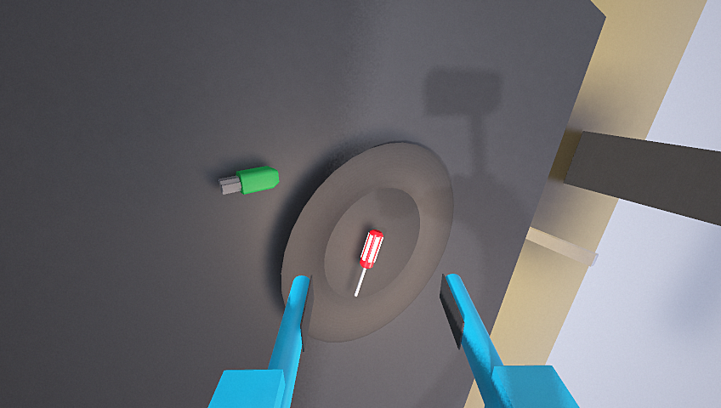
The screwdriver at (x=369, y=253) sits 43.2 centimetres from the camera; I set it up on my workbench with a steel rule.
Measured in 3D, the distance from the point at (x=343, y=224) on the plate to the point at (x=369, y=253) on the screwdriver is 6 centimetres.
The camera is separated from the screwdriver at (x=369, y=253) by 43.2 centimetres.
